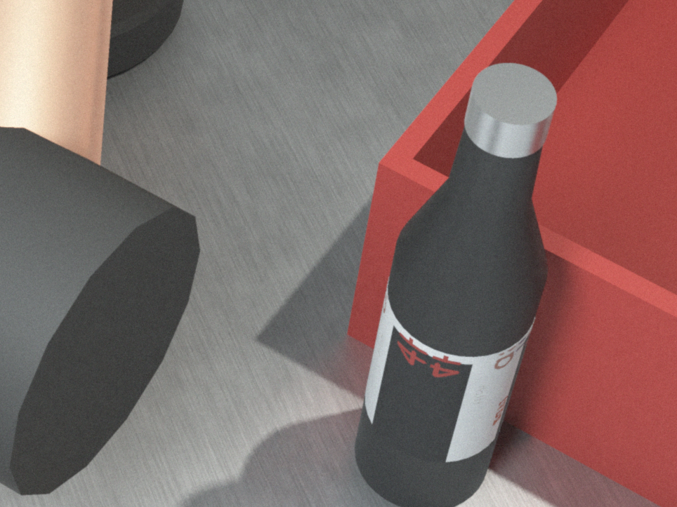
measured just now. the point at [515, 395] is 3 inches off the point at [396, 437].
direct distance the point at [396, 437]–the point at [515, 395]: 3 inches
